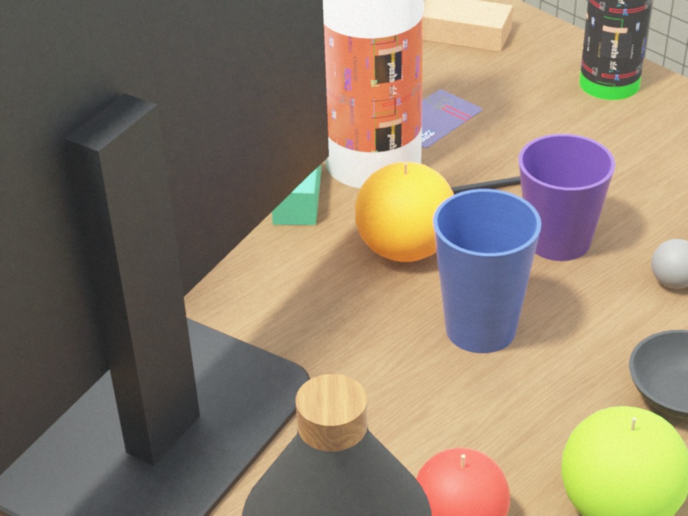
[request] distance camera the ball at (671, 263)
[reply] about 104.6 cm
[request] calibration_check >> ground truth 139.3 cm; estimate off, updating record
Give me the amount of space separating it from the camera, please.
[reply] 139.3 cm
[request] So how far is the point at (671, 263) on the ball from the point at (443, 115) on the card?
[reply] about 41.1 cm
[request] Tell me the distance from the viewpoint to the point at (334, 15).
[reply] about 144.3 cm
